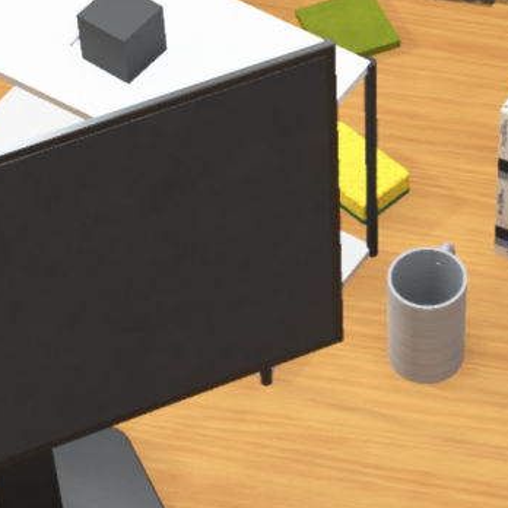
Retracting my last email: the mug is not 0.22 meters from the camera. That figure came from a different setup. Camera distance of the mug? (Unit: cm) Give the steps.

Physical size ≈ 12.5 cm
Opposite edges: (426, 247), (426, 383)
Size in the image = 383 − 247 = 136 px
Focal length ≈ 2650 px
Distance = focal length × physical size ÷ size in the image = 2650 × 12.5 ÷ 136 = 243.6 cm
